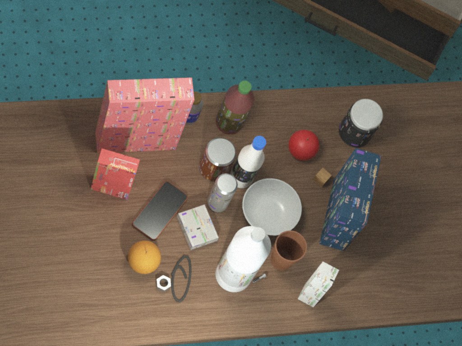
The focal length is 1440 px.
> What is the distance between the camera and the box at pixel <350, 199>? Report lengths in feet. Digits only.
10.9
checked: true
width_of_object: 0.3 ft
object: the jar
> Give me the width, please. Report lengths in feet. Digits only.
0.3
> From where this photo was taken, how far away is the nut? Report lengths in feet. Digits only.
12.2
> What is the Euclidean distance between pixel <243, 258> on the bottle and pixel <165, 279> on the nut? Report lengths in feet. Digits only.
1
